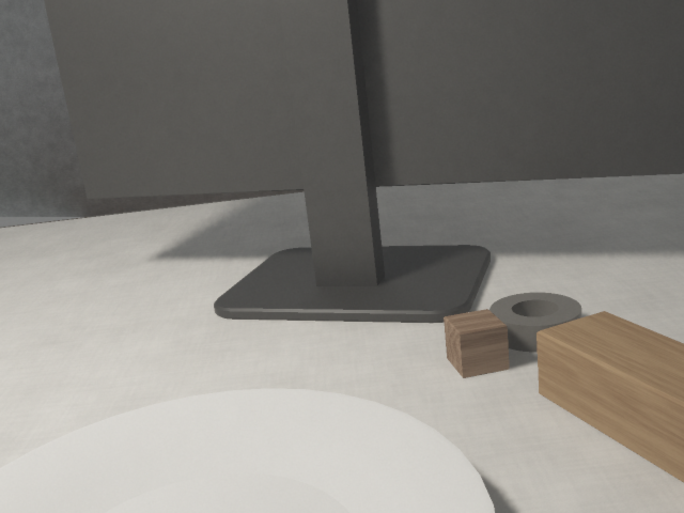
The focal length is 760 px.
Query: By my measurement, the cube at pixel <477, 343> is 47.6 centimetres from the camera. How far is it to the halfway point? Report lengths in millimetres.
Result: 238
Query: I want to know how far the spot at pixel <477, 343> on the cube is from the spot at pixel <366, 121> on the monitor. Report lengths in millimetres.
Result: 223
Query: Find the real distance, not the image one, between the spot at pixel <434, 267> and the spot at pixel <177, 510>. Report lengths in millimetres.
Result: 354
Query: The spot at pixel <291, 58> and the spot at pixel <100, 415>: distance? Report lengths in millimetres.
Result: 304
